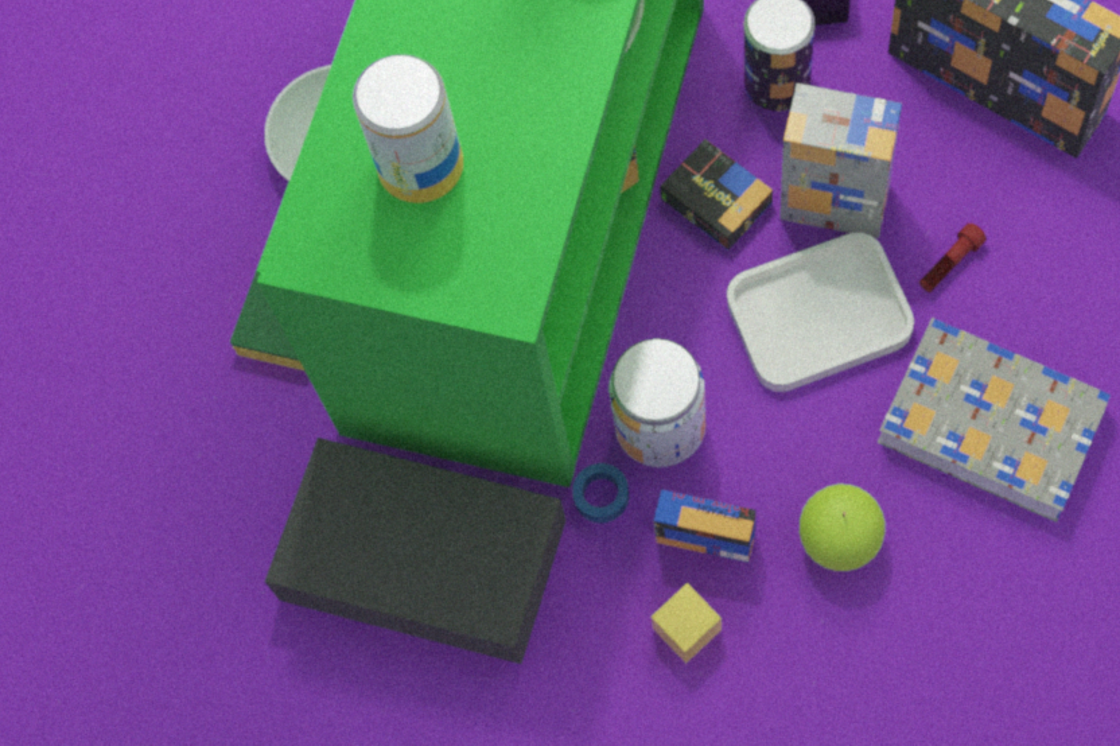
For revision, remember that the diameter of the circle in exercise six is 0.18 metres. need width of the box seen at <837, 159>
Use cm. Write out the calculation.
Depth ≈ 184.5 cm
Edges: (784, 150), (890, 170)
Size in pixels = √((890 - 784)² + (170 - 150)²) = 108 px
Focal length ≈ 2080 px
Real size = depth × size in pixels / focal length = 184.5 × 108 / 2080 = 9.6 cm
